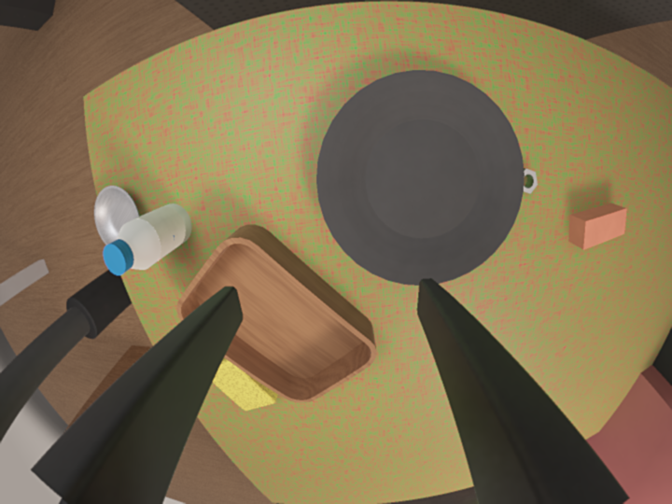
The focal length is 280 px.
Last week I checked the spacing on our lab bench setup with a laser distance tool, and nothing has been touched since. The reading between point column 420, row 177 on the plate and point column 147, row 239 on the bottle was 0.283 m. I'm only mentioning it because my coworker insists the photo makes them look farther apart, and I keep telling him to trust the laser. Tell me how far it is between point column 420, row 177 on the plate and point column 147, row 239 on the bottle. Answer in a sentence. A string stretched from point column 420, row 177 on the plate to point column 147, row 239 on the bottle would measure 0.283 m.
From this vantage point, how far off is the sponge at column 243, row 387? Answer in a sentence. The depth at the sponge at column 243, row 387 is 0.367 m.
